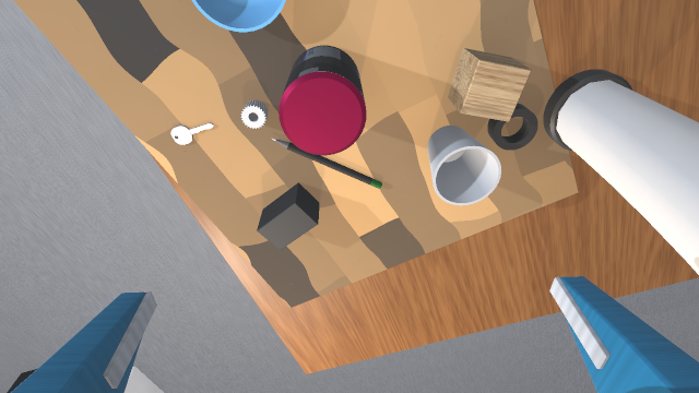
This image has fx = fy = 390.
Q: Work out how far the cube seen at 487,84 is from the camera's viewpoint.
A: 0.371 meters
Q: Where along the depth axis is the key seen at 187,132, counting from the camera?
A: 0.439 meters
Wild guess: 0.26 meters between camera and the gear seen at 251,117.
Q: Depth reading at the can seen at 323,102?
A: 0.316 meters
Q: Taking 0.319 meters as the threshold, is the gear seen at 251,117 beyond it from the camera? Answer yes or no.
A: Yes
